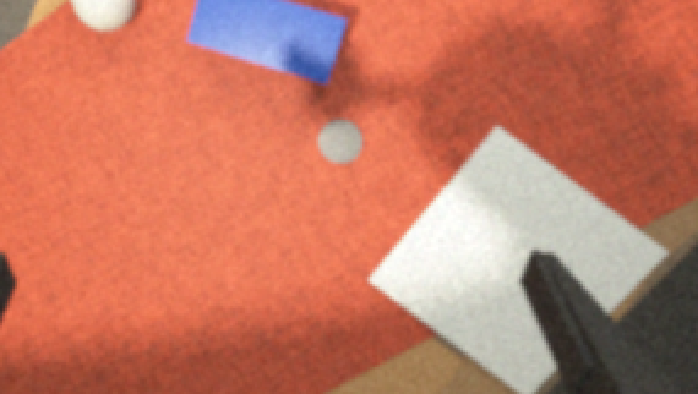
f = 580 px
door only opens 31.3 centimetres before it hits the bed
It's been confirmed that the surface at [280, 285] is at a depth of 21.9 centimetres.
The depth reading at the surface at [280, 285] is 21.9 centimetres.
